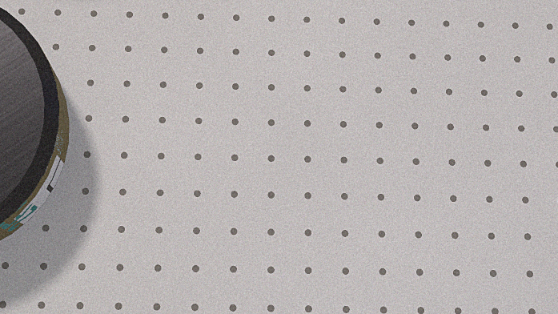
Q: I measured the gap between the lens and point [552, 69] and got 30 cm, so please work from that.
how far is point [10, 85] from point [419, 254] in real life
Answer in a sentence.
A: It comes to 13.5 cm.
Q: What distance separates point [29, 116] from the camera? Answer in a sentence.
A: The depth is 24.7 cm.
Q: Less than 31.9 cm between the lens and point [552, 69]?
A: yes
